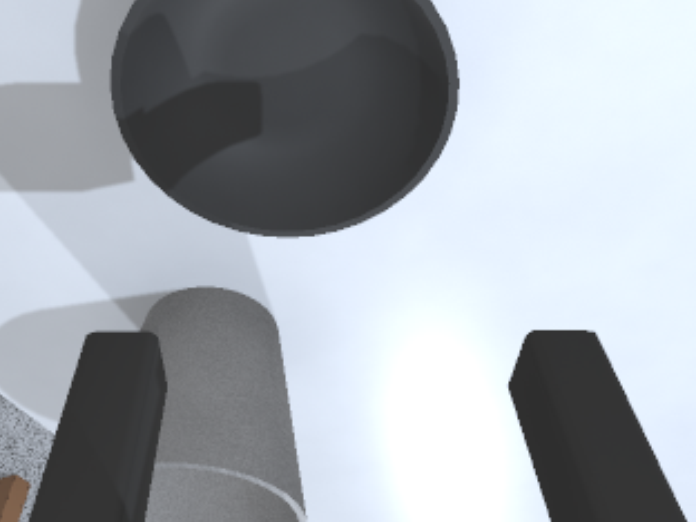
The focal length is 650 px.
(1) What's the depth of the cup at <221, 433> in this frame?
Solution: The cup at <221, 433> sits about 0.23 m away.
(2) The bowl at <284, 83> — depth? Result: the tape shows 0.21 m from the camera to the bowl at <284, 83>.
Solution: The camera is 0.21 m from the bowl at <284, 83>.
